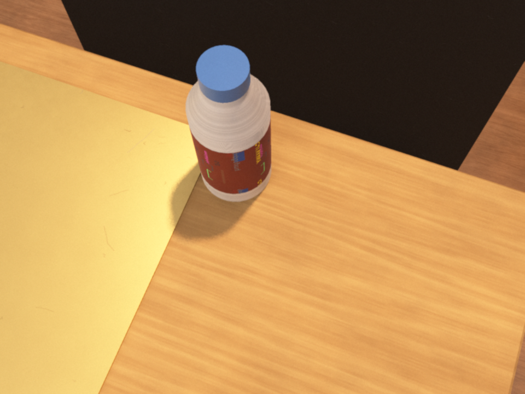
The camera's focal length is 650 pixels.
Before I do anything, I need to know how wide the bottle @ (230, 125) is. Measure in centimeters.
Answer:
Around 5 cm.
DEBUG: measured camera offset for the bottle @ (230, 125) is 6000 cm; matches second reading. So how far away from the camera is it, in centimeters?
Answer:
About 38 cm, going by the photo. Is 6000 cm a typo?
